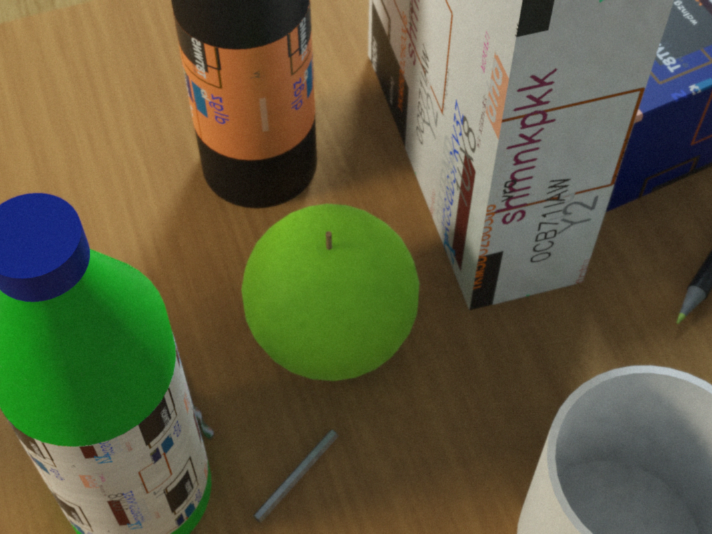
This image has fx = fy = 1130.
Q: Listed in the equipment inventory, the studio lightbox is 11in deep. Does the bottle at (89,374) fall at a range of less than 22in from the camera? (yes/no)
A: Yes.
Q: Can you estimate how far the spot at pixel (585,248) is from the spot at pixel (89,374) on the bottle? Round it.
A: 10in.
